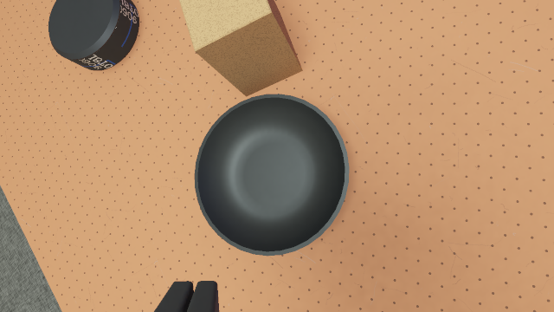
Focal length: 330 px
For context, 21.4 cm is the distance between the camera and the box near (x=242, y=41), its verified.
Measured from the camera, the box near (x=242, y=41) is 21.4 cm away.
